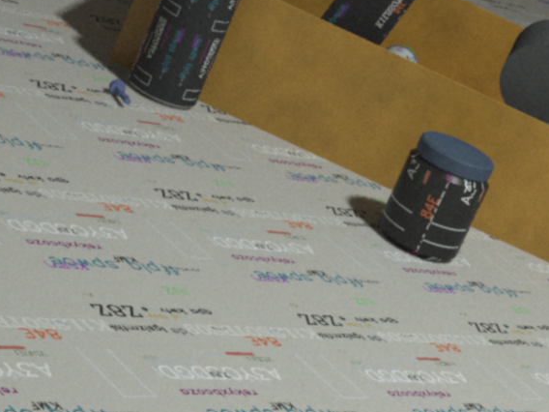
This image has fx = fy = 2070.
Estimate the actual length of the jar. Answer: 11 cm
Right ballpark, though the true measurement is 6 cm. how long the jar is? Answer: 6 cm
